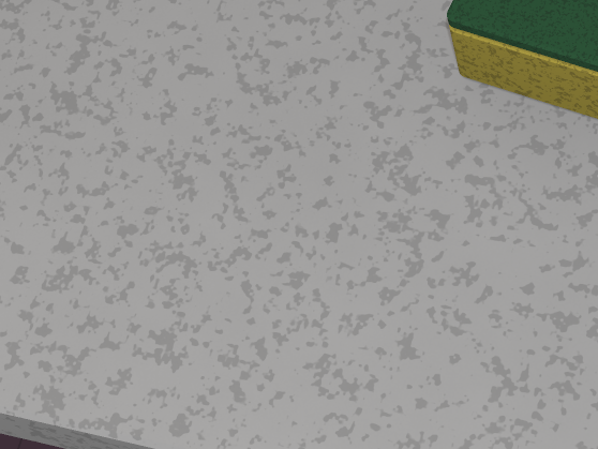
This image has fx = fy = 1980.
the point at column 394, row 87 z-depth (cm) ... 69.5
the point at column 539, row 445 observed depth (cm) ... 62.9
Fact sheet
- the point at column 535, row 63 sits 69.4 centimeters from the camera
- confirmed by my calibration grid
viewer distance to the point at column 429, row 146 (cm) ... 72.1
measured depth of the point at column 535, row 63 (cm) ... 69.4
